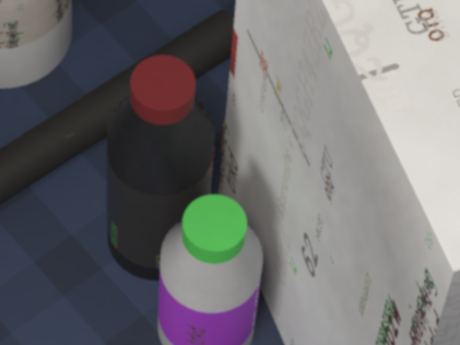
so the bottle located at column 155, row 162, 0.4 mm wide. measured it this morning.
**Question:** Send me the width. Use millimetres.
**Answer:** About 50 mm, going by the photo. Is 0.4 mm a typo?

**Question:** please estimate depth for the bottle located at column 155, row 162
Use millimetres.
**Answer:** About 1049 mm

